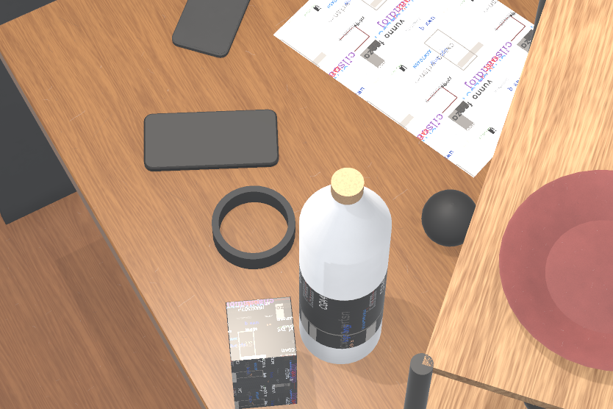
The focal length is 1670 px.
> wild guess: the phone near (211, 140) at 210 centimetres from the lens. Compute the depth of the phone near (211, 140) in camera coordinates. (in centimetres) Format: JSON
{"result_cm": 189}
